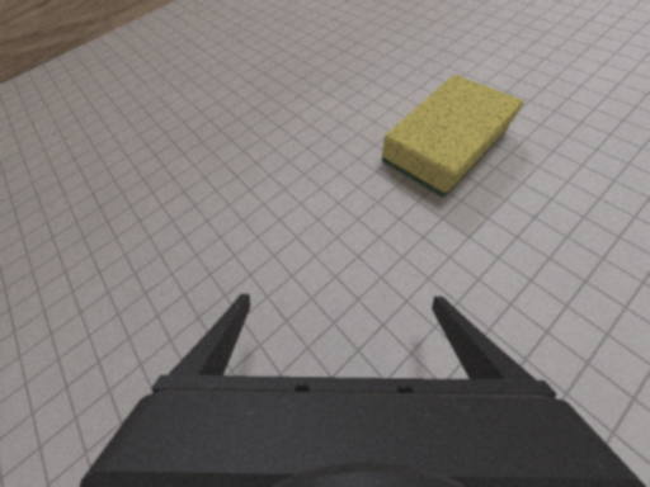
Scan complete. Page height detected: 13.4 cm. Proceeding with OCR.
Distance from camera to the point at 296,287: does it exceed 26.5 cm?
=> no
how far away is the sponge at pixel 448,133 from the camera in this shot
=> 21.3 cm
